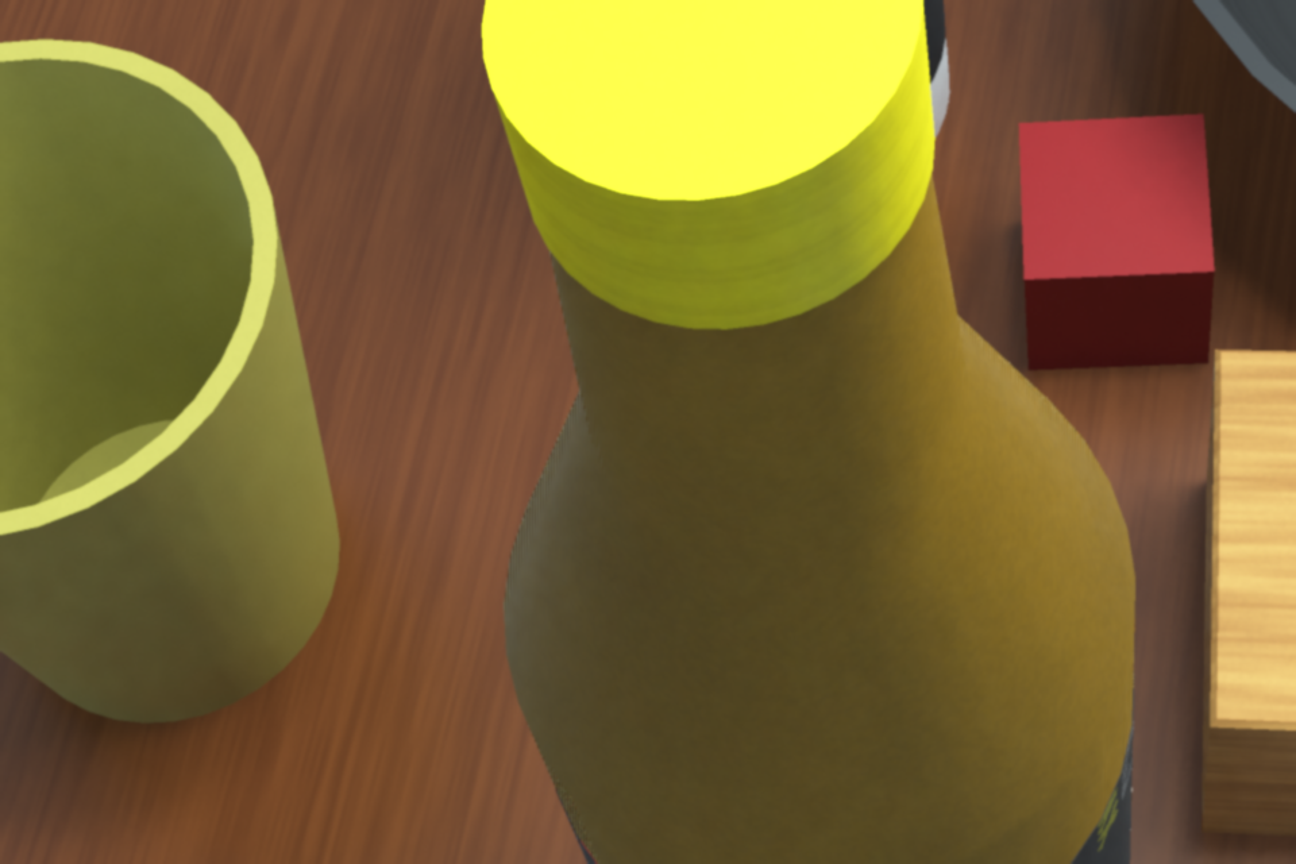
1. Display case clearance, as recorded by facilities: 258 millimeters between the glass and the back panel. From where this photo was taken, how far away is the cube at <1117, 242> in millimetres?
approximately 427 millimeters
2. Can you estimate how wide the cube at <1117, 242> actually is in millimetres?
approximately 26 millimeters
